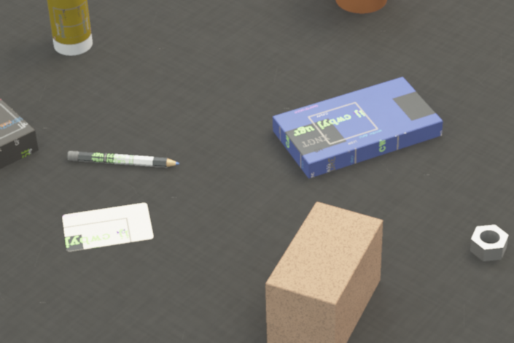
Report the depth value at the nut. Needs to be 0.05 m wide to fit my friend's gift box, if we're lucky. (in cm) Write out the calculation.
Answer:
Actual size: about 3.4 cm
Opposite edges: (471, 241), (506, 244)
Size in pixels = sqrt((506 - 471)^2 + (244 - 241)^2) = 35 px
Focal length: about 1360 px
Distance from the camera = focal length * actual size / size in pixels = 1360 * 3.4 / 35 = 132.1 cm
